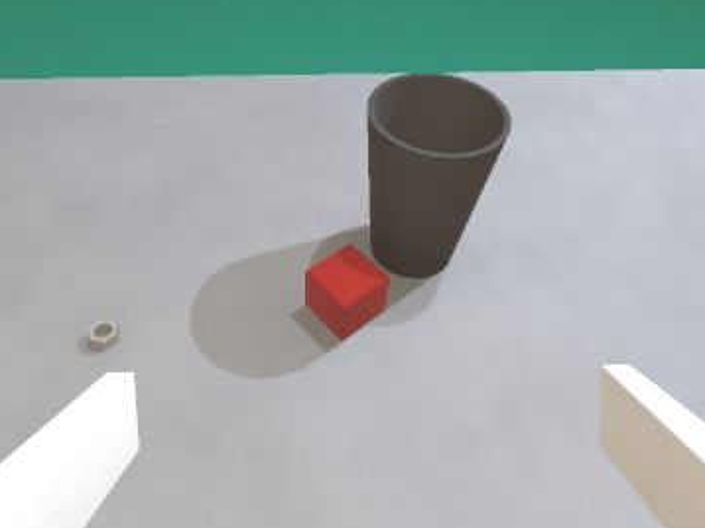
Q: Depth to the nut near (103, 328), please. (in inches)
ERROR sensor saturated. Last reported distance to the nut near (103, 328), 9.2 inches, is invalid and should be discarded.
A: Maybe 12.2 inches.
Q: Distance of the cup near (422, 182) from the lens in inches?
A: I'd estimate 11.1 inches.
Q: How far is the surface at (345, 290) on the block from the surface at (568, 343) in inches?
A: About 5 inches, straight-line.
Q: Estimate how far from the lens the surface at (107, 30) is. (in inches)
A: Estimated at 87.6 inches.
